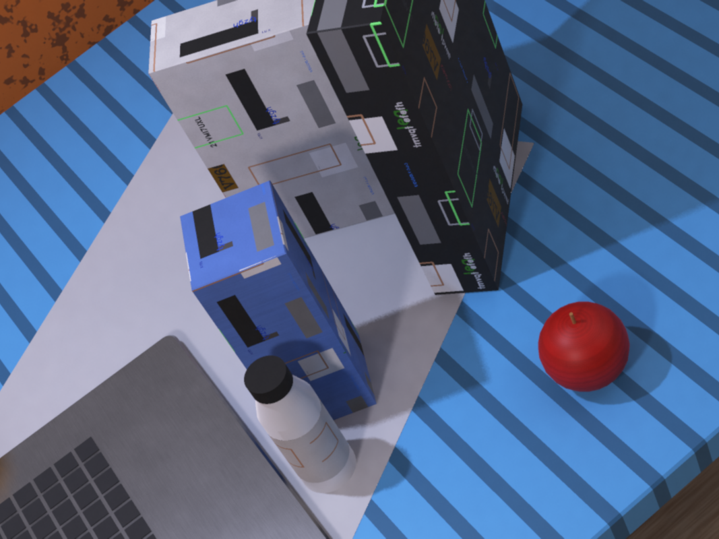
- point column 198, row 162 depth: 52 in
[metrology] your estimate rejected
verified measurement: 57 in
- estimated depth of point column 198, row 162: 57 in
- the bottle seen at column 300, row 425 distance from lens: 43 in
